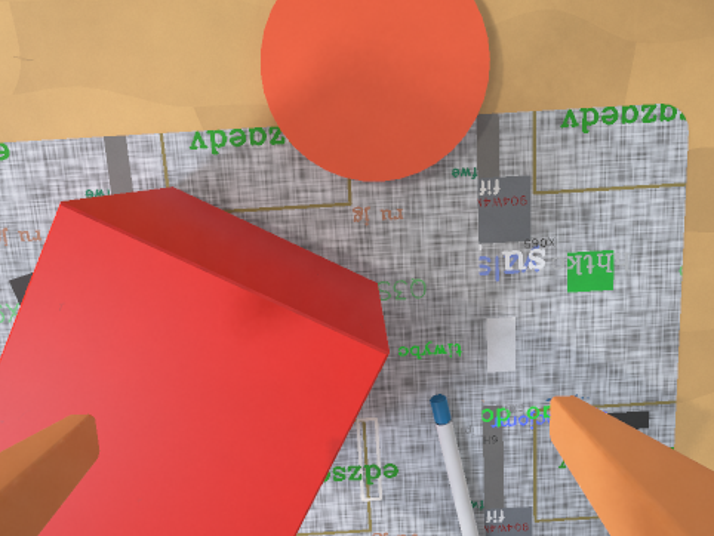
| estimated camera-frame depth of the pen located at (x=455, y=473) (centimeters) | 27 |
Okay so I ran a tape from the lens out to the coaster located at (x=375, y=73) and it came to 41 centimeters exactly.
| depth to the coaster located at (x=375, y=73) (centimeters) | 41 |
